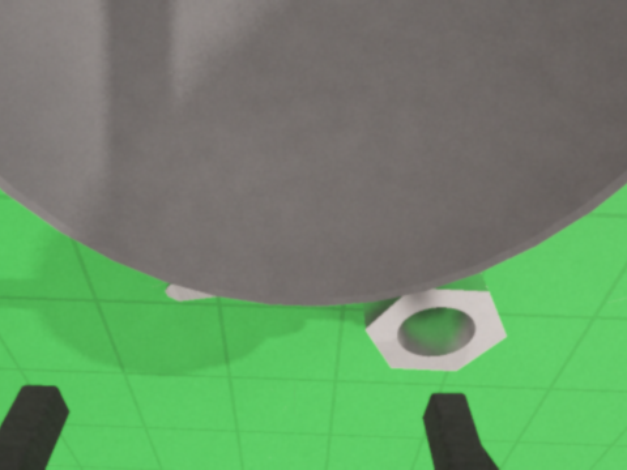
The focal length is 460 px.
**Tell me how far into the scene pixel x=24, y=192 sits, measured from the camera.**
Roughly 102 millimetres.

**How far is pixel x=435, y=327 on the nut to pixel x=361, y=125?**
Roughly 80 millimetres.

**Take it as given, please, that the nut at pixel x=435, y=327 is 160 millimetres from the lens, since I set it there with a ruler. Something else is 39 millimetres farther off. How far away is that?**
199 millimetres.

